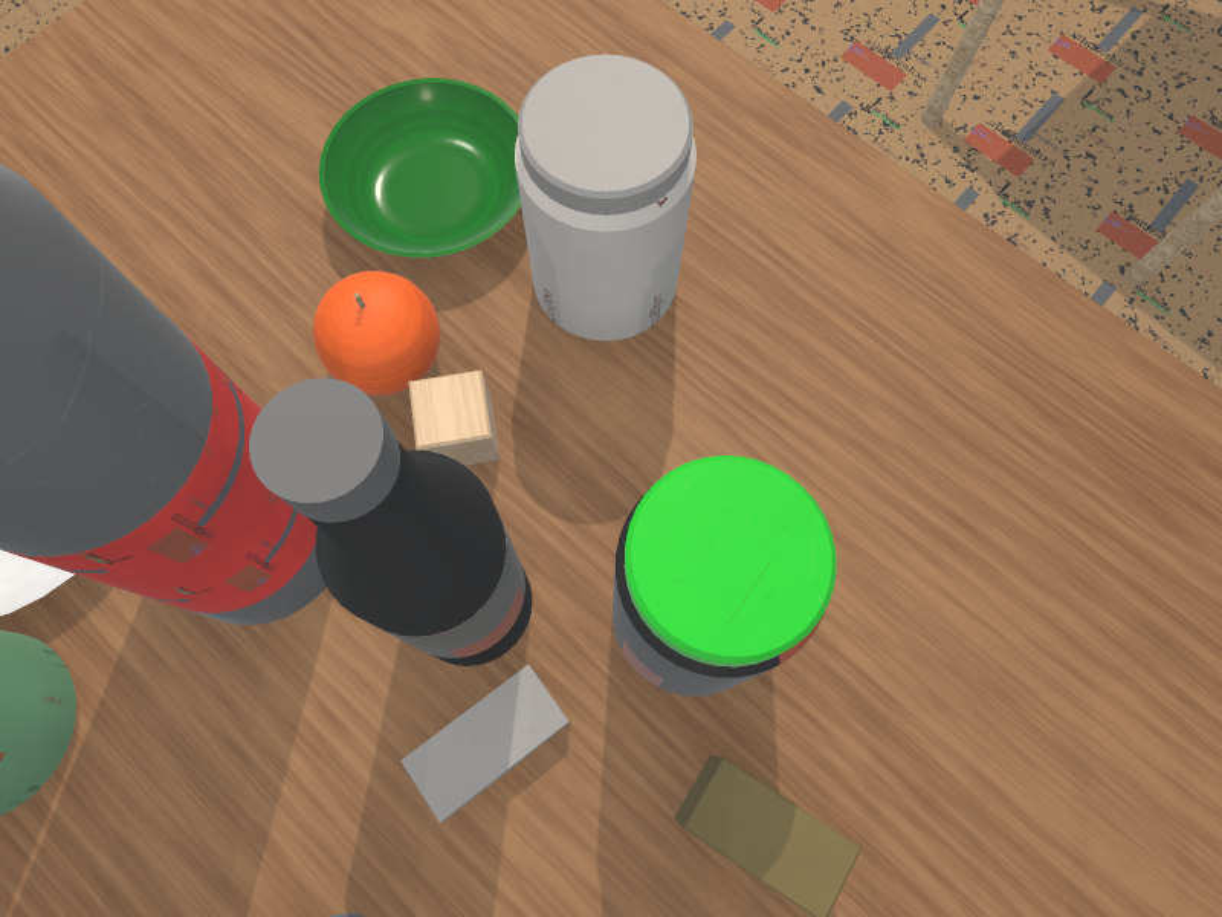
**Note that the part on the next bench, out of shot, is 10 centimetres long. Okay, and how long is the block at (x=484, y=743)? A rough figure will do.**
7 centimetres.

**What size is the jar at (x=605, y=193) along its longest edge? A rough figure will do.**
14 centimetres.

